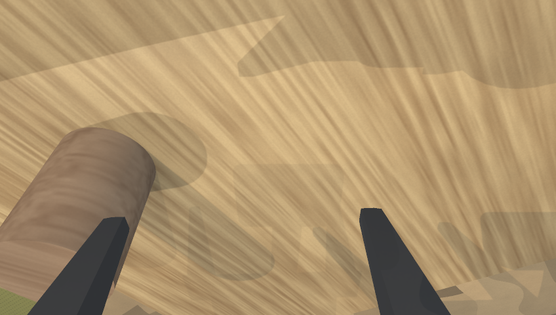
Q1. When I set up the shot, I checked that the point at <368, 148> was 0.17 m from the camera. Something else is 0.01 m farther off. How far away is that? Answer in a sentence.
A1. That would be 0.18 m.

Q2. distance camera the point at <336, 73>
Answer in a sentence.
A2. The depth at the point at <336, 73> is 0.144 m.

